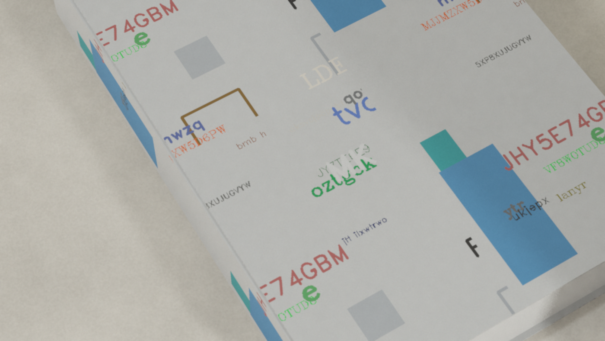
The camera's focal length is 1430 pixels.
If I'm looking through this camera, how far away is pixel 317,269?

approx. 15.7 inches

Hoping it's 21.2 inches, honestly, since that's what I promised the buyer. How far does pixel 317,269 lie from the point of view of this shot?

approx. 15.7 inches

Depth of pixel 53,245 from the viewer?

approx. 17.1 inches

